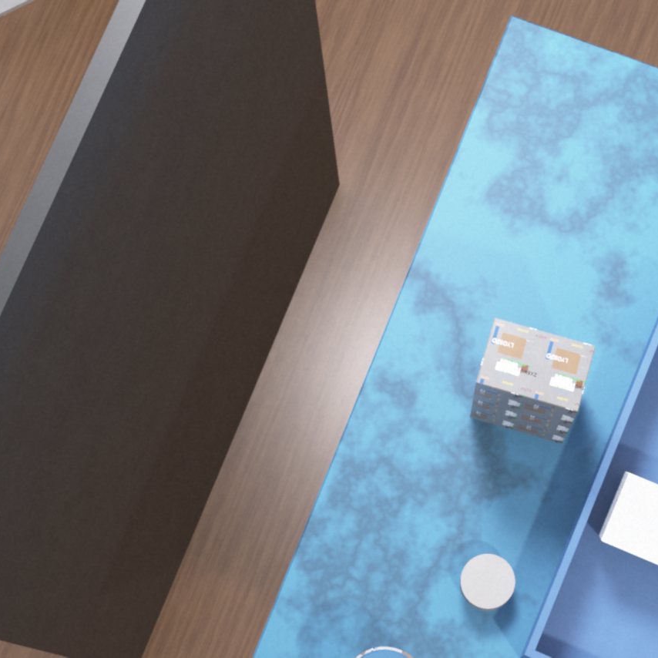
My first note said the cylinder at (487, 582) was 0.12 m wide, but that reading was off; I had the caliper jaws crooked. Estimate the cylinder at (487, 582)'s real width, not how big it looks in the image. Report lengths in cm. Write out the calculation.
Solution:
Depth: about 161.7 cm
Edge pixels: (460, 582), (514, 582)
Size in the image = 514 - 460 = 54 px
Focal length: about 1670 px
Actual size = depth * size in the image / focal length = 161.7 * 54 / 1670 = 5.2 cm
